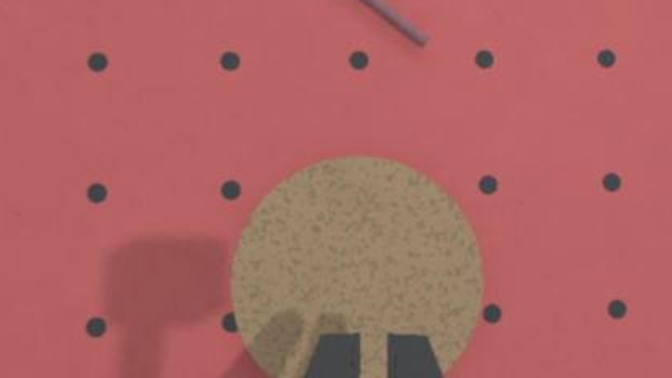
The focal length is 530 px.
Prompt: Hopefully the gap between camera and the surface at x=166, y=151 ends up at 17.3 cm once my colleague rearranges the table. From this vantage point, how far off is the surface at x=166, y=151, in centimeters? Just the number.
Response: 20.3

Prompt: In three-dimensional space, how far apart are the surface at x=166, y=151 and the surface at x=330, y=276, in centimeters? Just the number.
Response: 7.7

